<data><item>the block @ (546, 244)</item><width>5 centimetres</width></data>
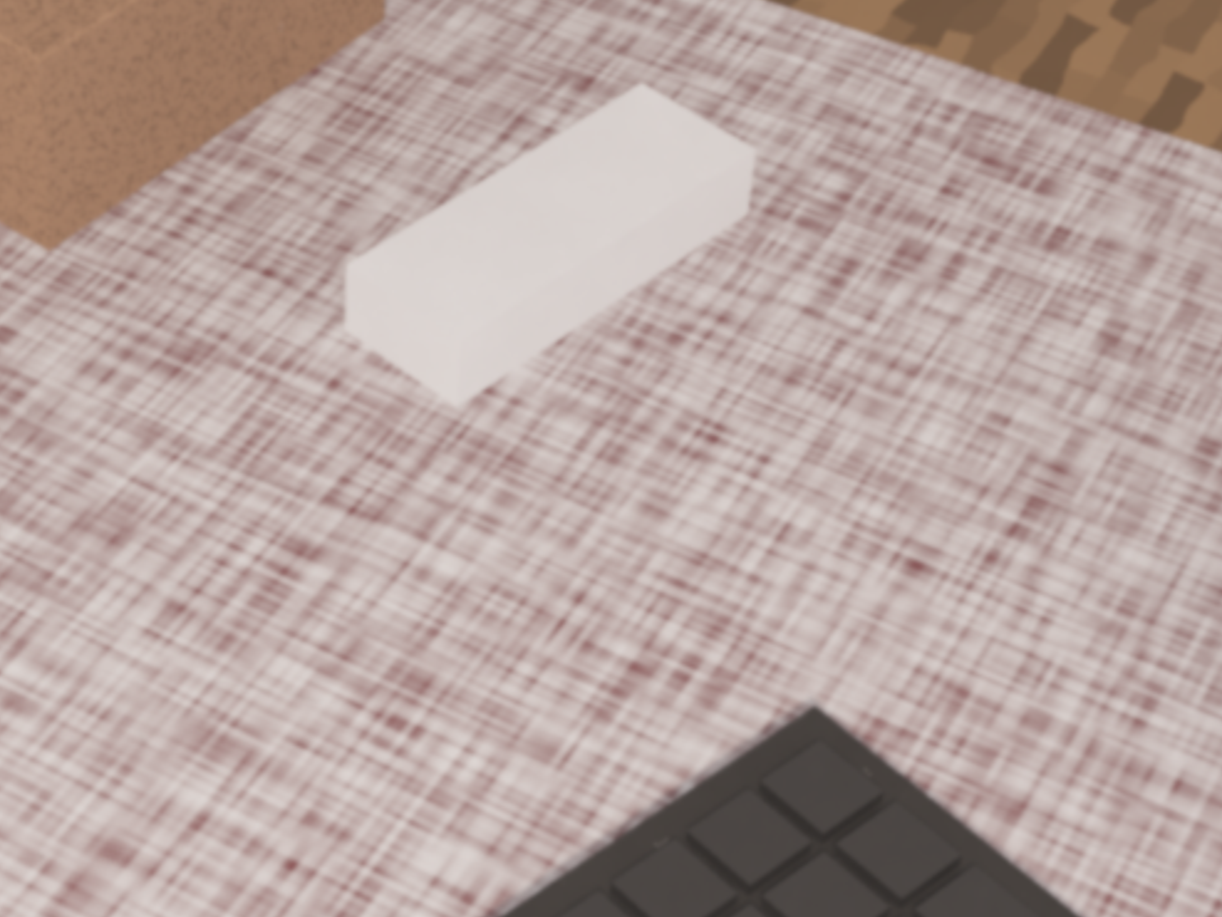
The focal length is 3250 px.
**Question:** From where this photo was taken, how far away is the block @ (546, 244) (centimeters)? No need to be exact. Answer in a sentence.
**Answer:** The camera is separated from the block @ (546, 244) by 92 centimetres.

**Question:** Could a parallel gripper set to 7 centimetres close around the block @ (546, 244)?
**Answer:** yes

